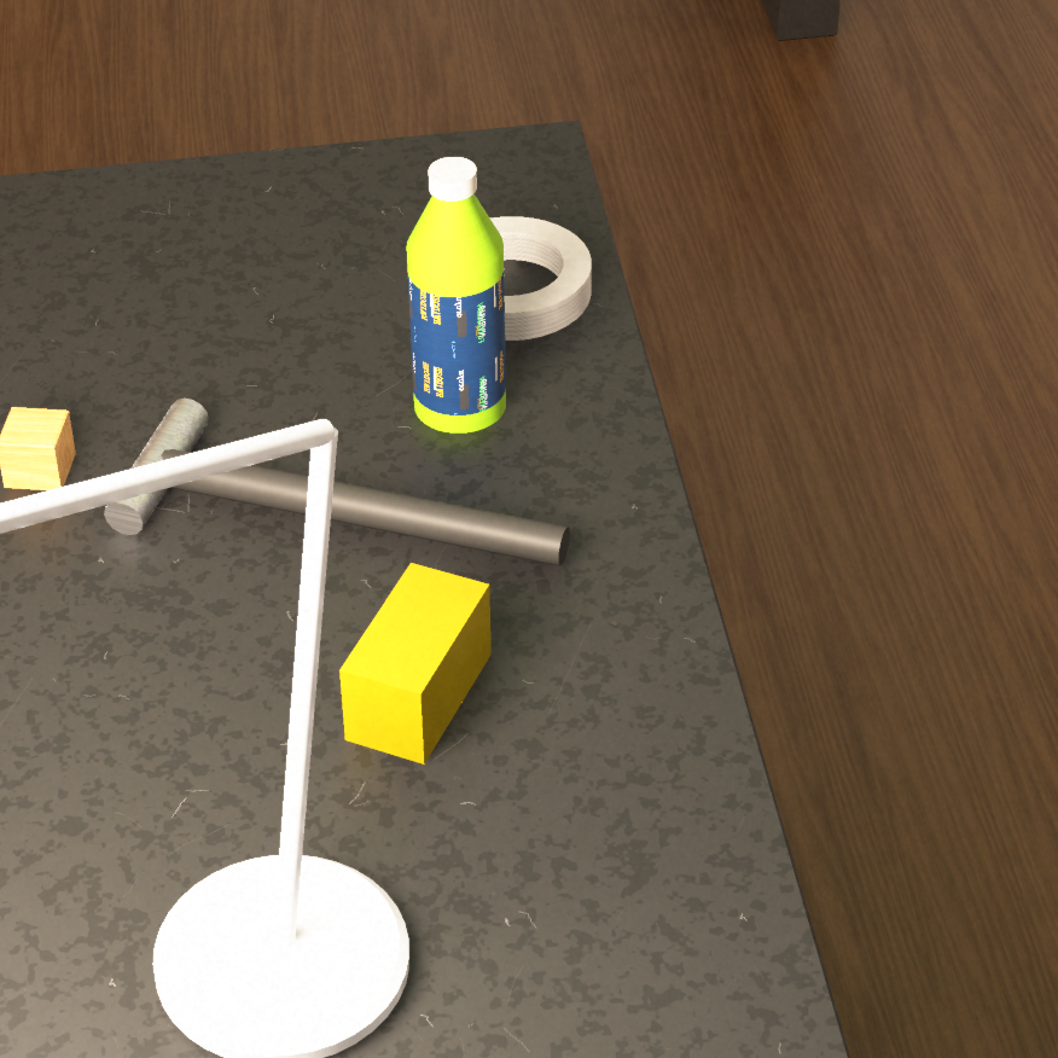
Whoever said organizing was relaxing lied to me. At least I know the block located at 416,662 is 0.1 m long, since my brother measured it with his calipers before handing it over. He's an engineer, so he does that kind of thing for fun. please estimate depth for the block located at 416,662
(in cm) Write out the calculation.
Physical size: about 10.0 cm (given)
Edge pixels: (364, 745), (465, 579)
Size in pixels = sqrt((465 - 364)^2 + (745 - 579)^2) = 194 px
Focal length: about 2580 px
Distance = focal length * physical size / size in pixels = 2580 * 10.0 / 194 = 133.0 cm
